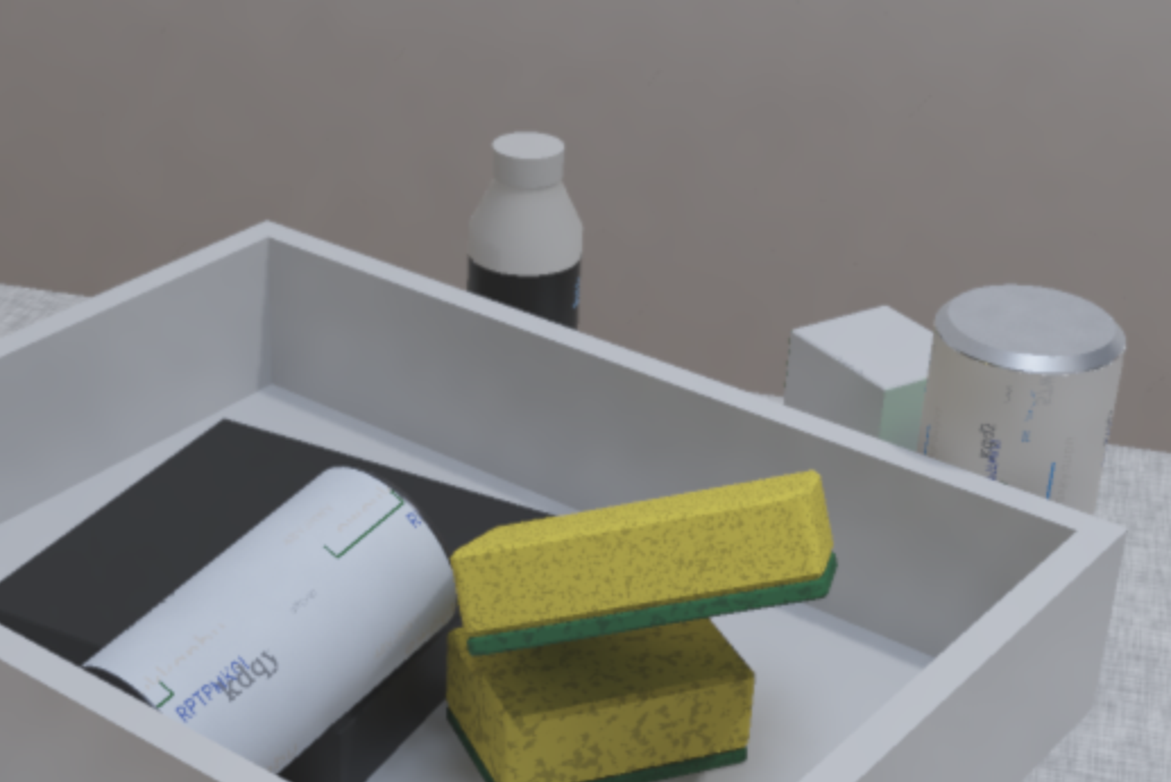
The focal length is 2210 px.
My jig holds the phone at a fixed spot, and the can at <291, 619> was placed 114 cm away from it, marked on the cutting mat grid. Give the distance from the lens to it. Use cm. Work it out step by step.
Distance from the camera = 114.0 cm, as given
Answer: 114.0 cm
